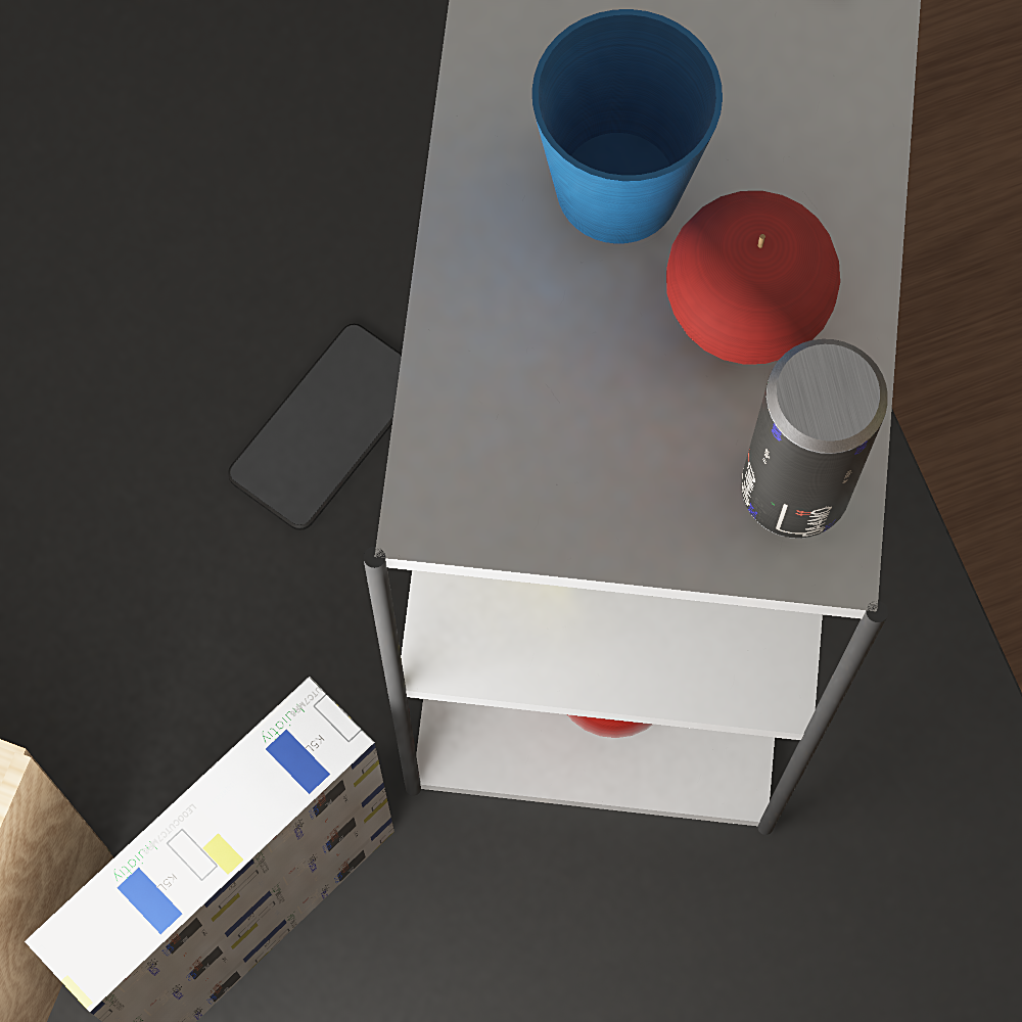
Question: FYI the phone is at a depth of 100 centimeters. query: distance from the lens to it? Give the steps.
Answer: Depth = 100.0 cm (your figure)
Answer: 100.0 cm
